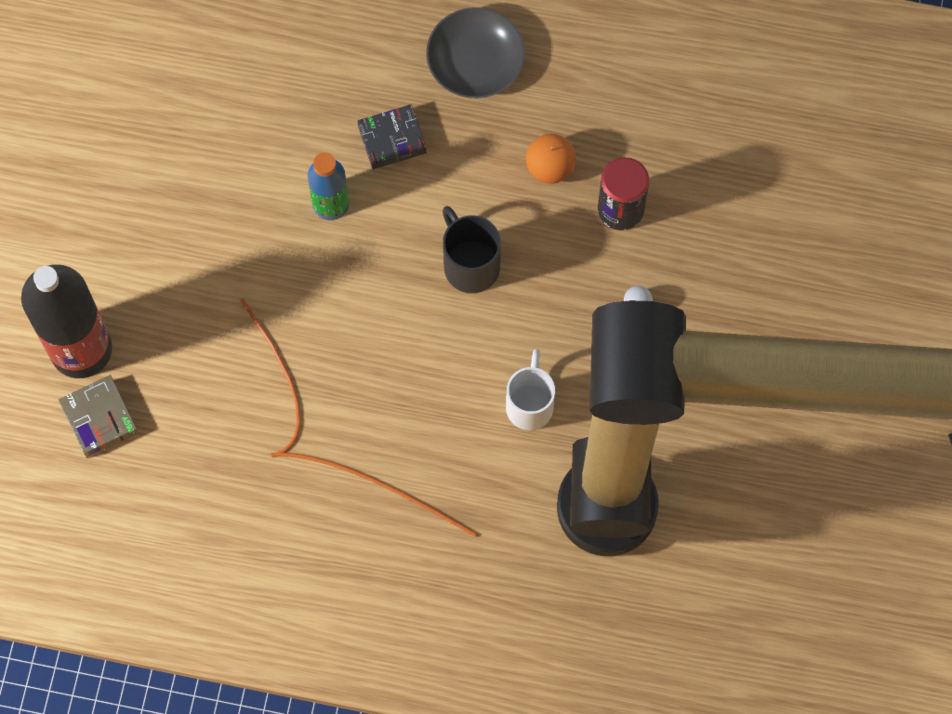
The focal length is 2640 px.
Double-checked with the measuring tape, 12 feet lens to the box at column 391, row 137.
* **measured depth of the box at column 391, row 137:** 12 feet
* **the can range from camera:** 11.6 feet
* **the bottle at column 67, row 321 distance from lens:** 11 feet
